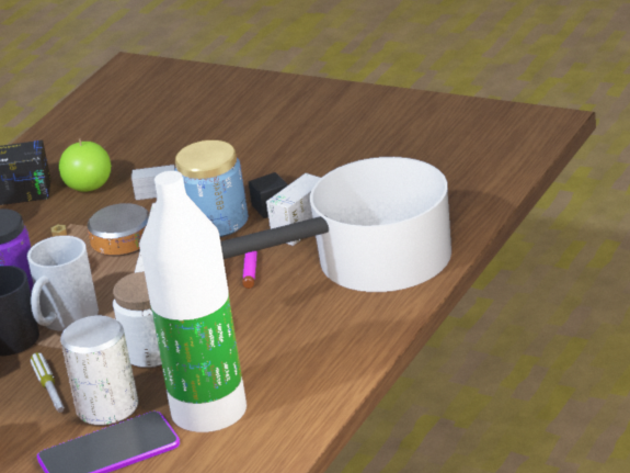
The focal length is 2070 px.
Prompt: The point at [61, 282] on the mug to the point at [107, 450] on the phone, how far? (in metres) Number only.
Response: 0.28

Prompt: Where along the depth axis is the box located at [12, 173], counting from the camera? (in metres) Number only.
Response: 2.88

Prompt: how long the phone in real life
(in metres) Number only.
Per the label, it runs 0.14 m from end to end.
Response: 0.14

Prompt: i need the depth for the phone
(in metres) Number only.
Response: 2.15

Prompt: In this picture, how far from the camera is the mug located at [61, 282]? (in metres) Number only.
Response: 2.34

